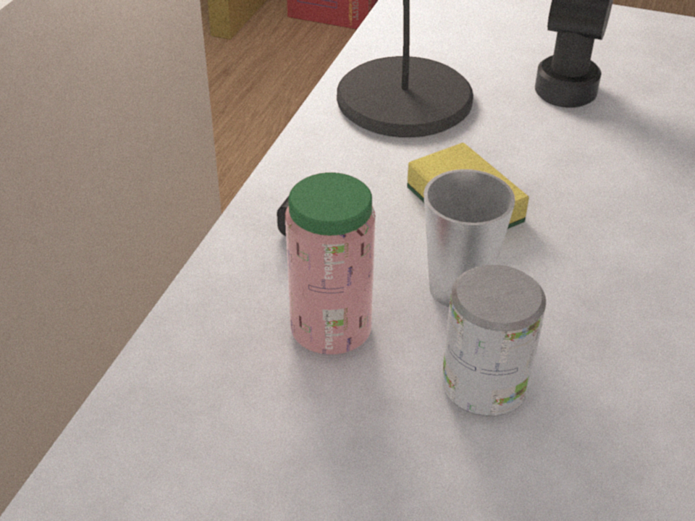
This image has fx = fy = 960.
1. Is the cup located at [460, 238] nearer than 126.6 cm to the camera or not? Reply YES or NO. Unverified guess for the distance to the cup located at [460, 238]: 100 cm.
YES
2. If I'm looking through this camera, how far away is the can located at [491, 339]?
73.8 cm.
